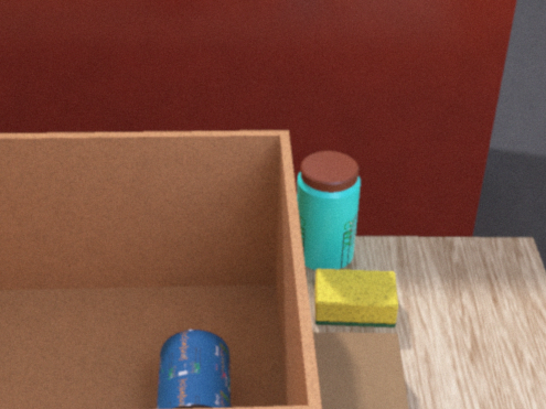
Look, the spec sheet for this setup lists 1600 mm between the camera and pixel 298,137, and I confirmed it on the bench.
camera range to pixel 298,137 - 1600 mm
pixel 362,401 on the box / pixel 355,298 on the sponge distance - 178 mm
